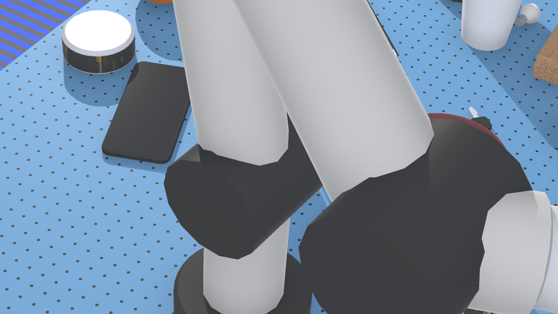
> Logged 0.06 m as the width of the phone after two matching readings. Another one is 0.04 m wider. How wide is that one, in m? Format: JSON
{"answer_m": 0.1}
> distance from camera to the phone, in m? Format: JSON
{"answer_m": 1.03}
